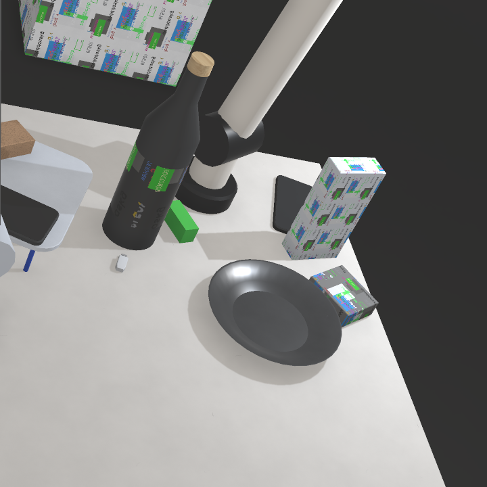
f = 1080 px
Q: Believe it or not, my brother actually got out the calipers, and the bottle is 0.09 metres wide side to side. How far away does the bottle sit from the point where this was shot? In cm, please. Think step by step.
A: Actual span = 9.0 cm (from the question)
Edge pixels: (136, 138), (190, 162)
Apparent span = √((190 − 136)² + (162 − 138)²) = 59 px
Distance from the camera = focal length × actual span / apparent span = 1080 × 9.0 / 59 = 164.7 cm
